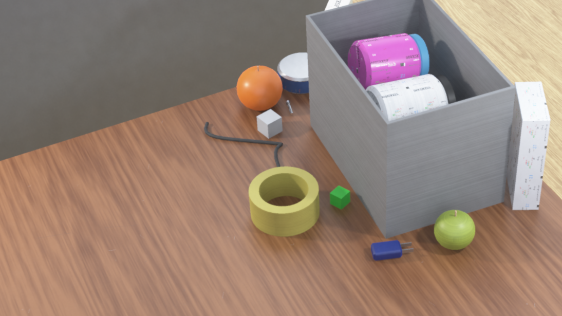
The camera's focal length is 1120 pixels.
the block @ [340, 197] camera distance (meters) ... 1.72
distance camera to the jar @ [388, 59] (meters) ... 1.71
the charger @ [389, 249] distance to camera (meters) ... 1.63
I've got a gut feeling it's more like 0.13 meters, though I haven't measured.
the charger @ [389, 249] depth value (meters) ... 1.63
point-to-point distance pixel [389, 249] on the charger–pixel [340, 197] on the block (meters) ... 0.13
